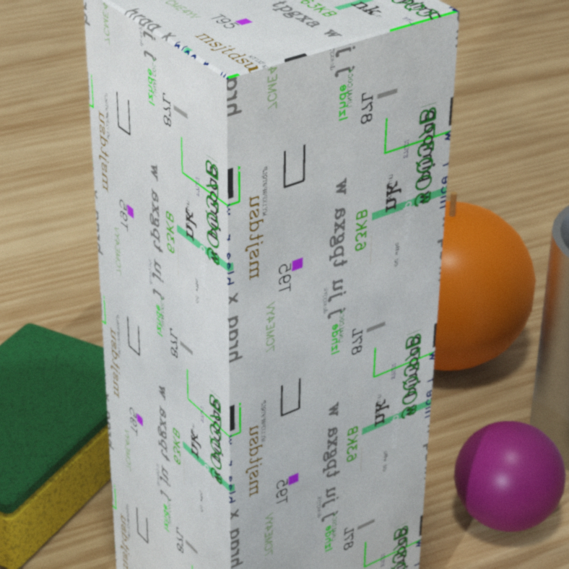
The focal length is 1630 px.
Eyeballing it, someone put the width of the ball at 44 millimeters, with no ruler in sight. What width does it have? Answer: 39 millimeters.
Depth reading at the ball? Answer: 568 millimeters.
